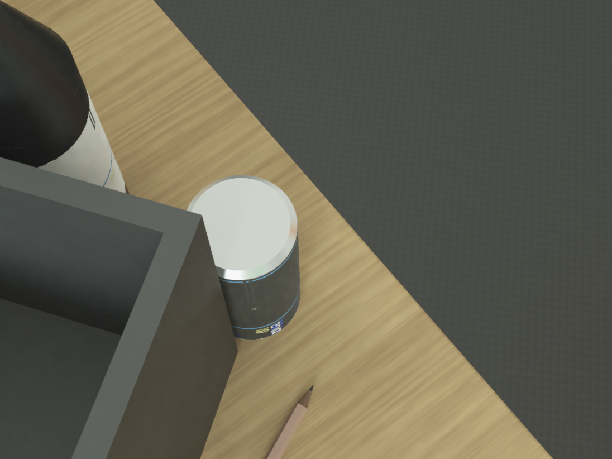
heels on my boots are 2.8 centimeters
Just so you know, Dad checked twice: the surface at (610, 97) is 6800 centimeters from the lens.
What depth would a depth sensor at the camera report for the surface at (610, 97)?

It looks closer to 178.1 centimeters, so I'd double-check that 6800 centimeters.

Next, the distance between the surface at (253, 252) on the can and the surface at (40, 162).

~12.7 centimeters

